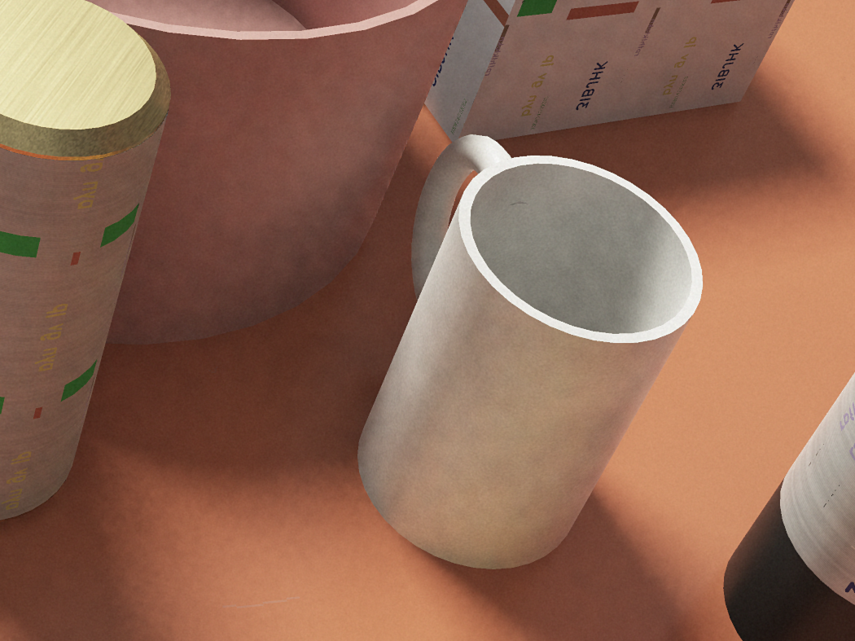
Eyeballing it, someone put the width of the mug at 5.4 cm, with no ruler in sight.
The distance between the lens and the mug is 47.4 cm.
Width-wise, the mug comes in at 6.6 cm.
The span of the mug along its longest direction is 11.4 cm.
